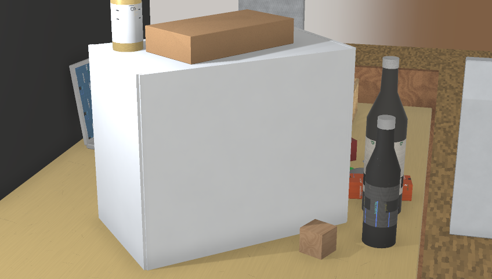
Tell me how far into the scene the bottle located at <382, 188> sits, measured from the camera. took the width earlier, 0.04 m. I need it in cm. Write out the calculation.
True size: about 4.0 cm (your figure)
Opposite edges: (365, 180), (399, 182)
Size in pixels = sqrt((399 - 365)^2 + (182 - 180)^2) = 34 px
Focal length: about 810 px
Distance = focal length * true size / size in pixels = 810 * 4.0 / 34 = 95.3 cm
